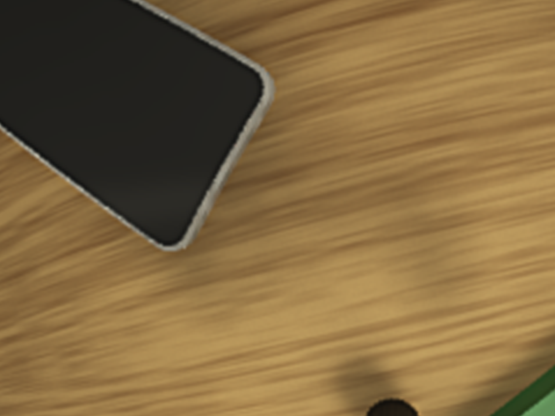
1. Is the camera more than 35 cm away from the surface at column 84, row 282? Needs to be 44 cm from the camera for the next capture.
no
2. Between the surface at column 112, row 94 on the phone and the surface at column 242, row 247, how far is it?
Roughly 8 cm in a straight line.
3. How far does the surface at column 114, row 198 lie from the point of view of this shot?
Roughly 19 cm.
